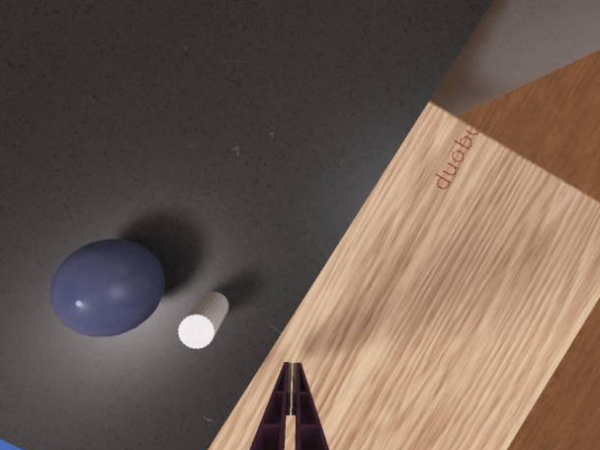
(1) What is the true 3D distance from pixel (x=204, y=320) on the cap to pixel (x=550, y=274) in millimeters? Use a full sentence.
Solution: A string stretched from pixel (x=204, y=320) on the cap to pixel (x=550, y=274) would measure 195 millimetres.
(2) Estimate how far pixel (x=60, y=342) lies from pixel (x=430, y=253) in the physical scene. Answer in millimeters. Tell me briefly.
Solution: Straight-line distance, pixel (x=430, y=253) to pixel (x=60, y=342): 212 millimetres.
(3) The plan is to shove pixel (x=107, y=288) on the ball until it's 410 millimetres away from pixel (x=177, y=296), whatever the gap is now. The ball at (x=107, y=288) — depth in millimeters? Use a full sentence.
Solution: Relative to the camera, the ball at (x=107, y=288) sits at a depth of 123 millimetres.
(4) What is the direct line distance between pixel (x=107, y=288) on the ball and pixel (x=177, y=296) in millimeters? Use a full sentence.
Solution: Measured in 3D, the distance from pixel (x=107, y=288) on the ball to pixel (x=177, y=296) is 47 millimetres.
